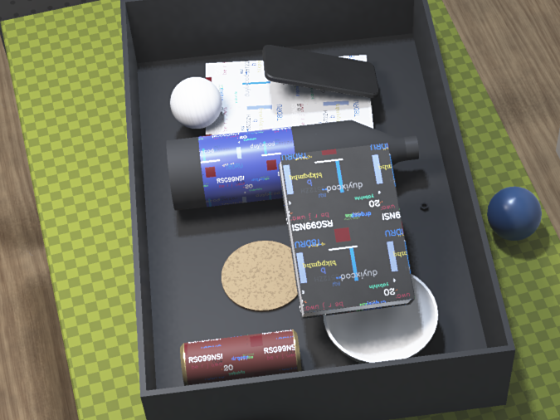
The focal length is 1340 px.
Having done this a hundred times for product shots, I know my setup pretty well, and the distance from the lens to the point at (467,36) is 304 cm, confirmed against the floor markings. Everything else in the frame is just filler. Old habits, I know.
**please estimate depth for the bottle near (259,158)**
181 cm.

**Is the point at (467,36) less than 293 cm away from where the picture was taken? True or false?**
False.

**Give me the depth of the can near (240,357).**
That's 167 cm.

